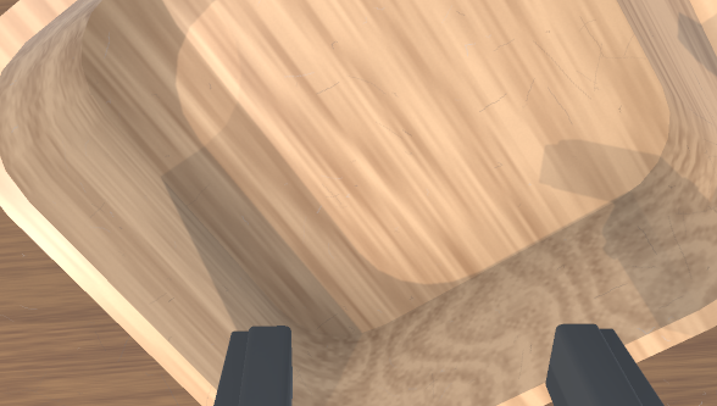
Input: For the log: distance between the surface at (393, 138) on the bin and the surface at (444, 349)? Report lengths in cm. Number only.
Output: 7.8
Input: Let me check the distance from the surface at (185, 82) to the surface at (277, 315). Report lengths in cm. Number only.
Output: 10
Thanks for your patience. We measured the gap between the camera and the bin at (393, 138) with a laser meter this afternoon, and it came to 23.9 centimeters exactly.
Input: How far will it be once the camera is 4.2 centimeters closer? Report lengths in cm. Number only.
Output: 19.7
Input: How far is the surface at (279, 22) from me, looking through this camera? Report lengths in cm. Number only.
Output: 21.9
